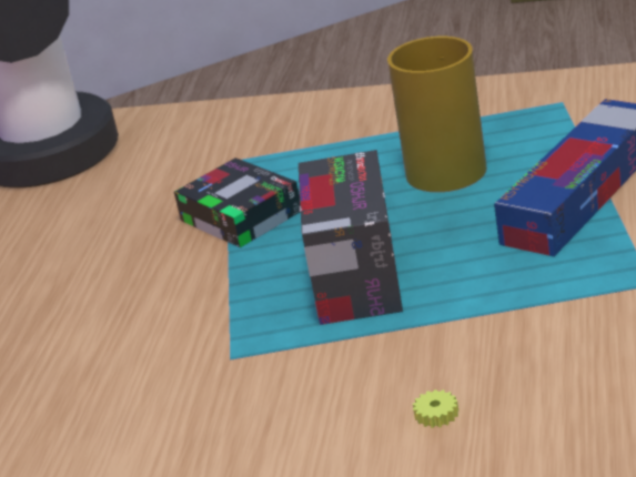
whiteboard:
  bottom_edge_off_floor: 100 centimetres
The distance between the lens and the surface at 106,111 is 143.4 centimetres.
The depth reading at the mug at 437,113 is 122 centimetres.
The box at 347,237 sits 107.7 centimetres from the camera.
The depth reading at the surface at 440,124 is 122.5 centimetres.
